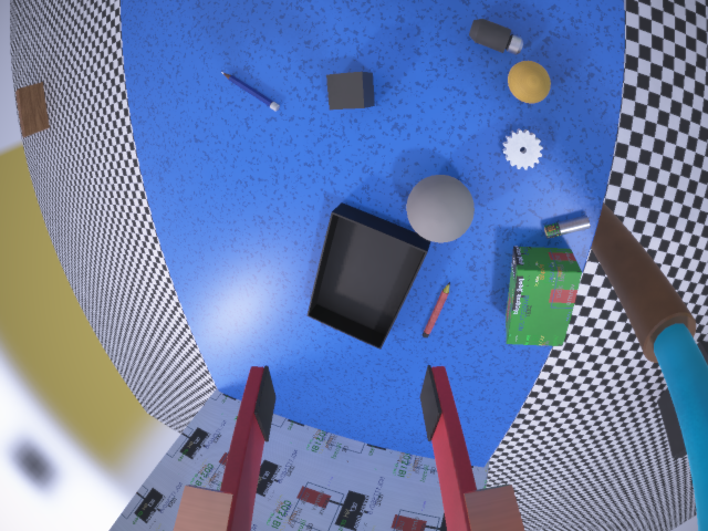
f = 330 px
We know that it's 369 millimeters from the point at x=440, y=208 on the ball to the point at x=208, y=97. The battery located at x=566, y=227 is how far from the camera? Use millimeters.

326 millimeters

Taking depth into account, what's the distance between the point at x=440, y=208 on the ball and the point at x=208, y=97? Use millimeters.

369 millimeters

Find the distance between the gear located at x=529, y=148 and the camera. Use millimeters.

303 millimeters

